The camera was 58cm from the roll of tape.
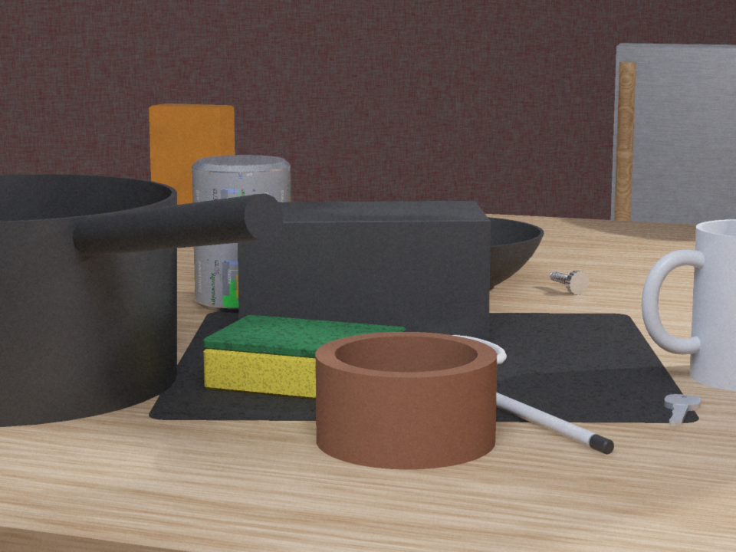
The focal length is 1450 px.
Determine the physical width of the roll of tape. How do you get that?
Depth ≈ 58.0 cm (given)
Opposite edges: (316, 400), (495, 400)
Apparent size = 495 − 316 = 179 px
True size = depth × apparent size / focal length = 58.0 × 179 / 1450 = 7.2 cm
